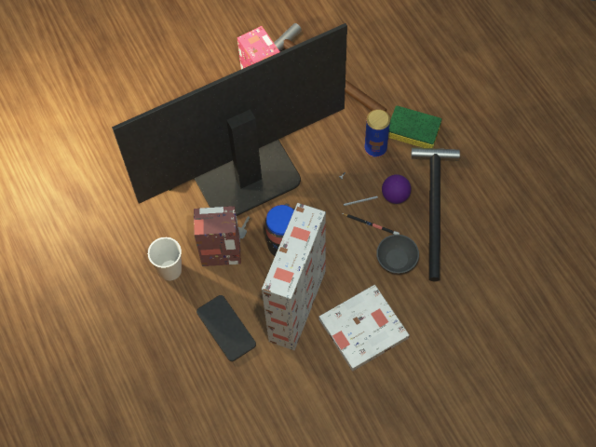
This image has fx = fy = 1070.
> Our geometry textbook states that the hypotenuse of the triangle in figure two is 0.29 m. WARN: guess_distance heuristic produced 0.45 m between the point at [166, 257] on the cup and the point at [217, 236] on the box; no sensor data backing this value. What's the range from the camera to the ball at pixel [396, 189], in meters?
2.39 m
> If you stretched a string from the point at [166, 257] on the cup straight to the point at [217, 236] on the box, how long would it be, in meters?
0.19 m
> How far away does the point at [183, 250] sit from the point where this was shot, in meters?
2.41 m
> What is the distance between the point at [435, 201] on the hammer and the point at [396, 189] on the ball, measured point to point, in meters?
0.1 m
